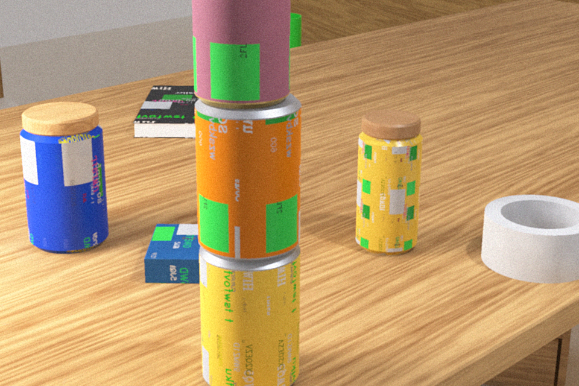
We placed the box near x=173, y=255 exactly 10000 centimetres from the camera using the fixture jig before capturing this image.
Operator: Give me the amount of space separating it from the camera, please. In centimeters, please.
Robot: 10000 centimetres can't be right. It looks like about 94.7 centimetres.
